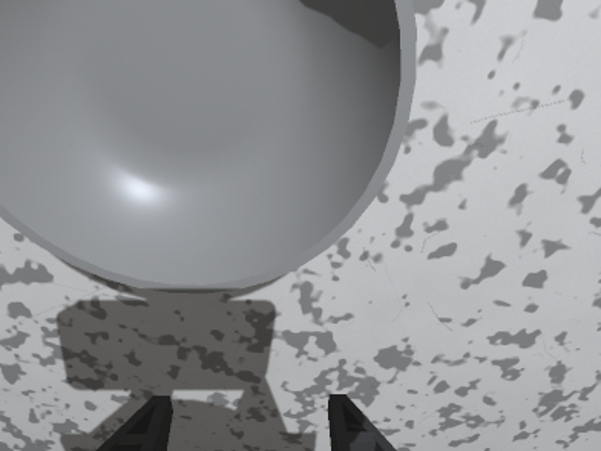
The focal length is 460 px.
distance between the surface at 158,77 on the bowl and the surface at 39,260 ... 8 centimeters.
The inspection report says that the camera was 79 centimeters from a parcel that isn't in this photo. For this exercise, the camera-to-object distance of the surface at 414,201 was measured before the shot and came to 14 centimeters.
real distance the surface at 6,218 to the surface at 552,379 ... 20 centimeters.
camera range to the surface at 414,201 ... 14 centimeters.
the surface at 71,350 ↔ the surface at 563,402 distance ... 20 centimeters.
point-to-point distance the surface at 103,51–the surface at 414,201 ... 9 centimeters.
